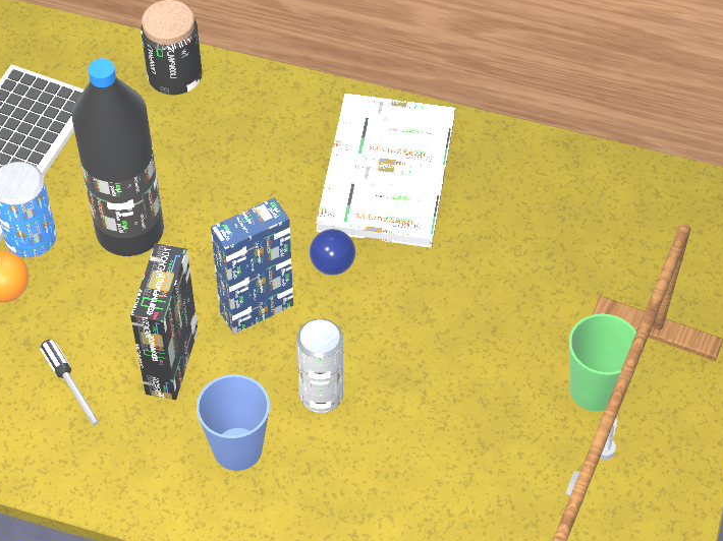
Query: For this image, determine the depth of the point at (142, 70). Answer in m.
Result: 2.36 m
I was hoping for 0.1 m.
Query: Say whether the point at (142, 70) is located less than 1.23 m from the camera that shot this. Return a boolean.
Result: false
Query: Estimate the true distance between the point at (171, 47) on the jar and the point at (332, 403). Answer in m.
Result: 0.54 m
